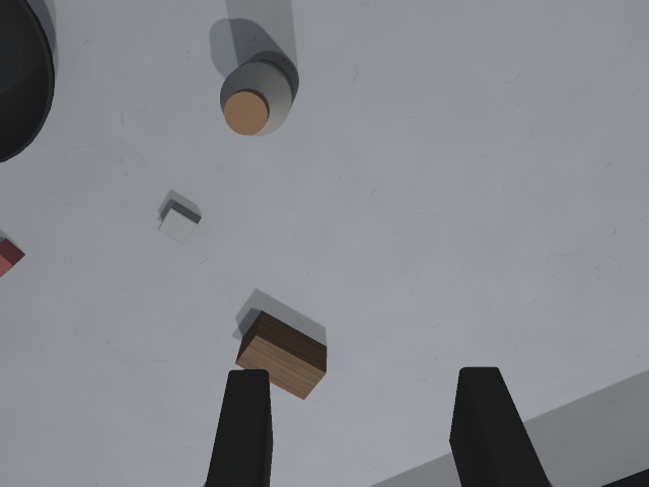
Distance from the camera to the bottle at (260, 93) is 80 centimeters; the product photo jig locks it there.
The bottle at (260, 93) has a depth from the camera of 80 centimeters.
